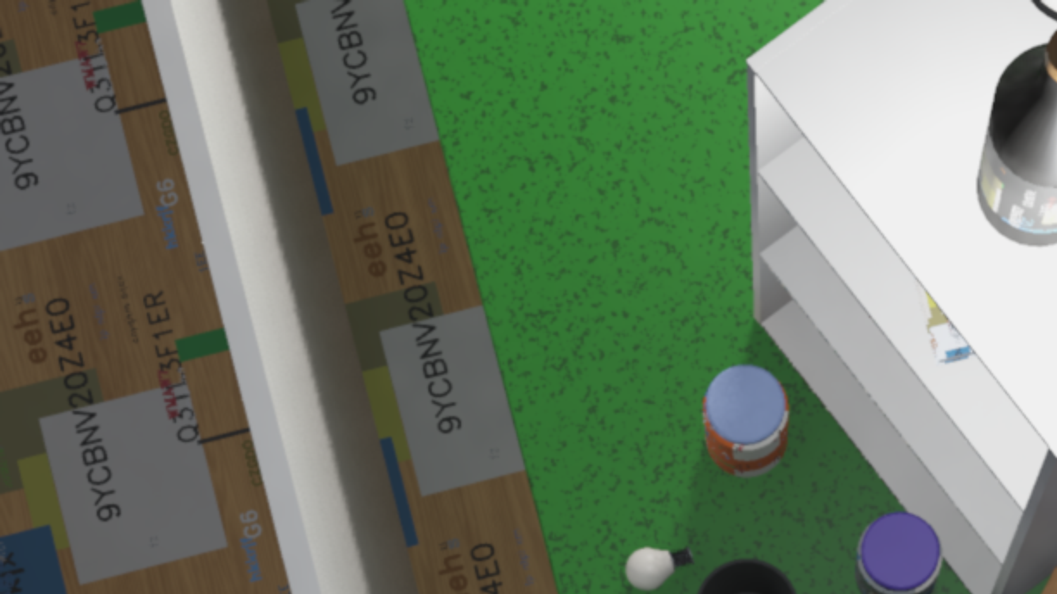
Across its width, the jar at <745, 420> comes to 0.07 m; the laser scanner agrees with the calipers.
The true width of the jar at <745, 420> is 0.07 m.
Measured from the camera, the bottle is 2.43 m away.
